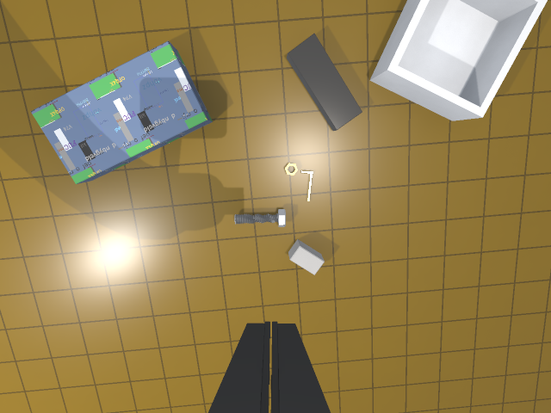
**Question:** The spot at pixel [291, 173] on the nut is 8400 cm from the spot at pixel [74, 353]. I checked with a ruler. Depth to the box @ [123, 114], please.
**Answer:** approx. 29.4 cm

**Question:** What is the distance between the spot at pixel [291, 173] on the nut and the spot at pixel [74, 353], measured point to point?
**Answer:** It looks closer to 36.1 cm, so I'd double-check that 8400 cm.

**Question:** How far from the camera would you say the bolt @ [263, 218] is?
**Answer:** approx. 33.9 cm

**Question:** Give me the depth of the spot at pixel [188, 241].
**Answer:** approx. 35.7 cm

